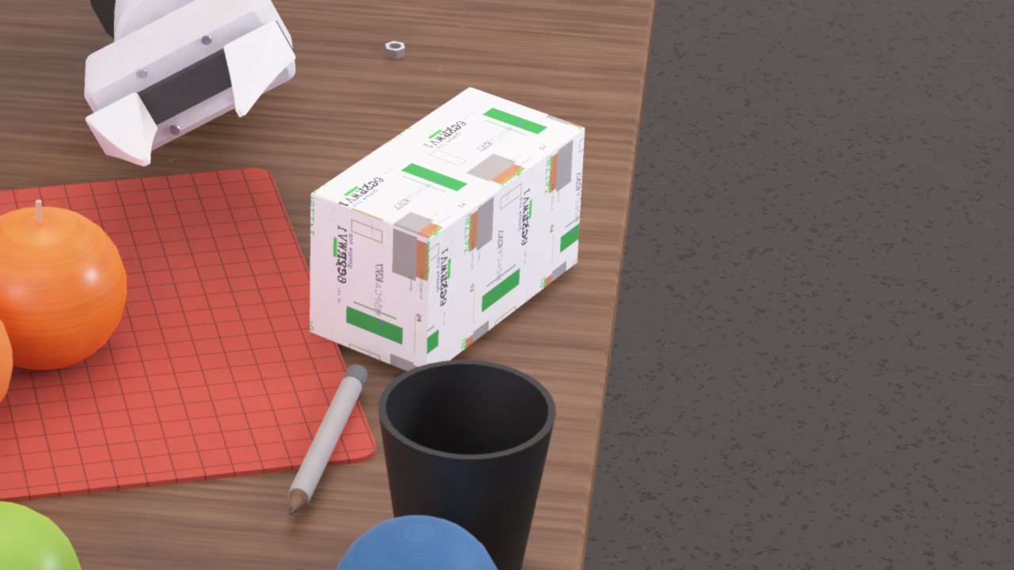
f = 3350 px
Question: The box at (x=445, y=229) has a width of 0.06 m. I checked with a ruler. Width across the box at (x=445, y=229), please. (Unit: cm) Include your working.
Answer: Physical size = 6.0 cm (as stated)
No estimate is needed, so the answer is 6.0 cm.
